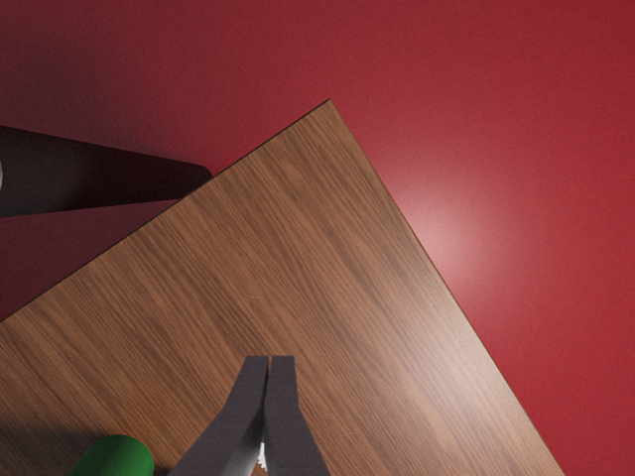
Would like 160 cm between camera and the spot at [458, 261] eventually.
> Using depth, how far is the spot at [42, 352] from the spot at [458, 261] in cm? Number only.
102.8
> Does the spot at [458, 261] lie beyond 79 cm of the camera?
Yes.
